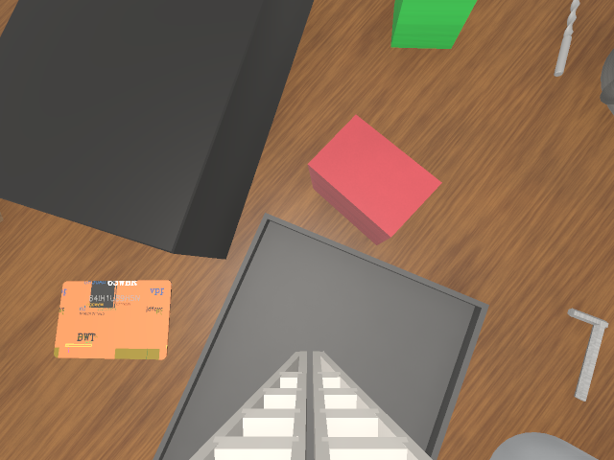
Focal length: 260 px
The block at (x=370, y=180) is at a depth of 141 mm.
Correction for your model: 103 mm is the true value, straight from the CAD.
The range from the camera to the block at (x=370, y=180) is 103 mm.
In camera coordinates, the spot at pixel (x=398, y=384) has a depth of 118 mm.
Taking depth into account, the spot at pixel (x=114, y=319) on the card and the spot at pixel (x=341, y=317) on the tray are 118 mm apart.
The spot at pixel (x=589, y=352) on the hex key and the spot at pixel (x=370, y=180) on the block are 122 mm apart.
